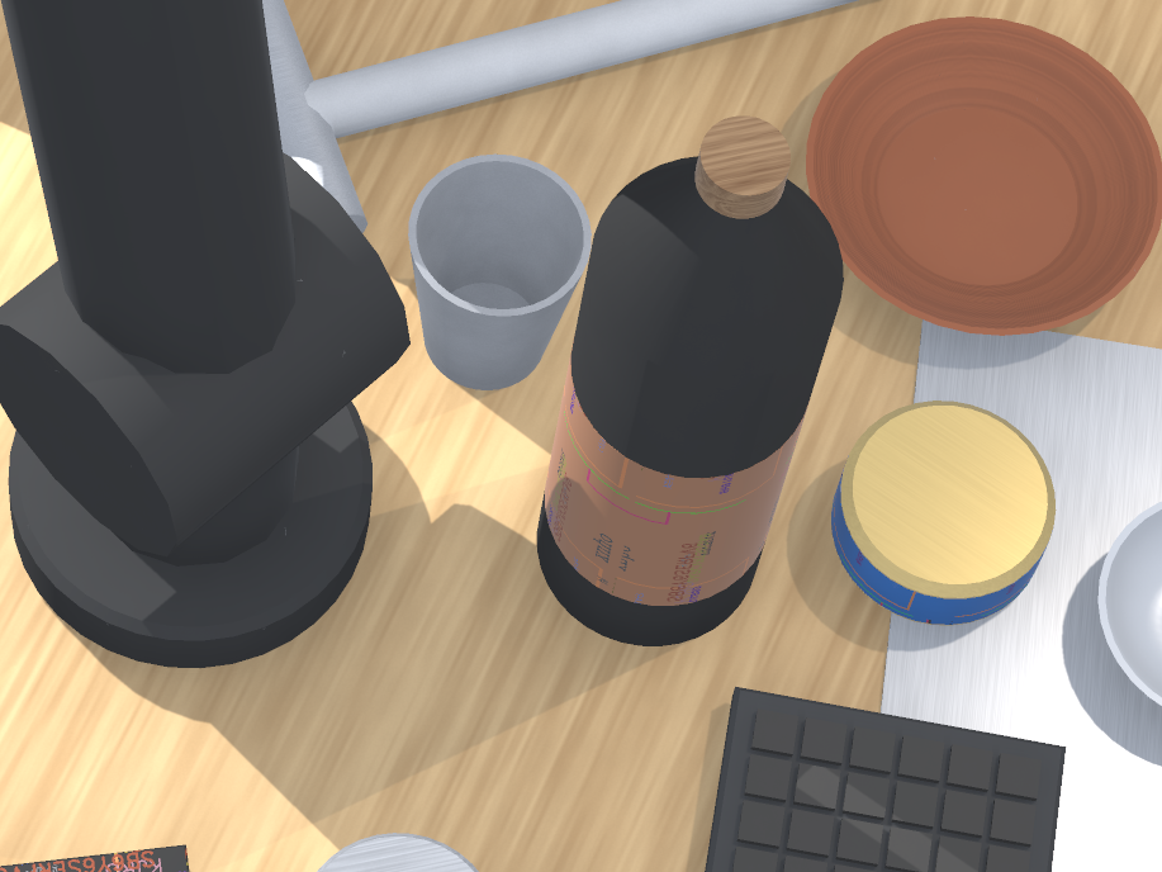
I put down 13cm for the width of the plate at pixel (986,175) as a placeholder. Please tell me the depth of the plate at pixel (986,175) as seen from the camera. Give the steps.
Actual span: about 14.8 cm
Opposite edges: (817, 108), (1154, 243)
Span in pixels = sqrt((1154 - 817)^2 + (243 - 108)^2) = 363 px
Focal length: about 4260 px
Distance = focal length * actual span / span in pixels = 4260 * 14.8 / 363 = 173.7 cm
